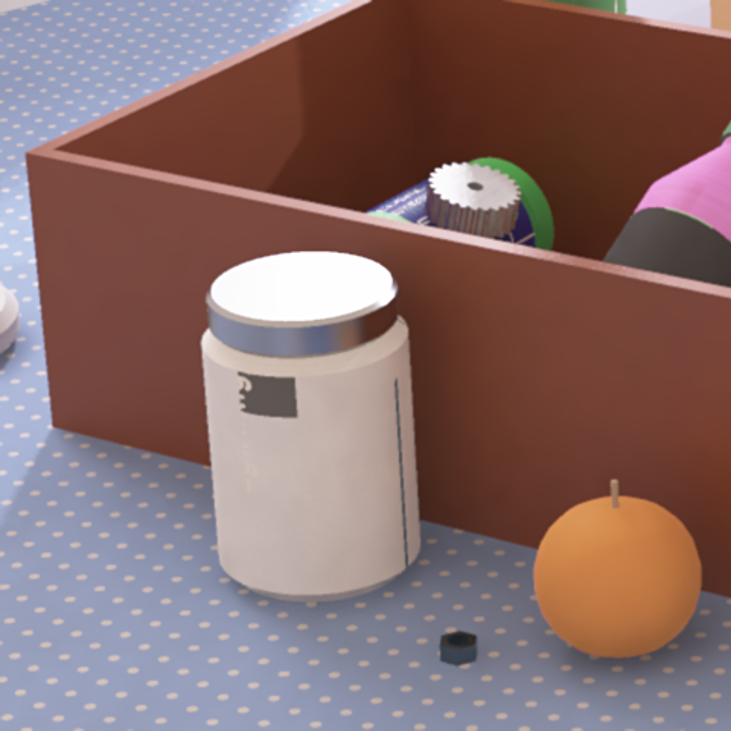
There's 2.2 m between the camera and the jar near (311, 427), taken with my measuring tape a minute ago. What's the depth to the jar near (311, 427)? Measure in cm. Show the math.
Distance ≈ 220.0 cm (from the question)
There's nothing to calculate: the depth is 220.0 cm.
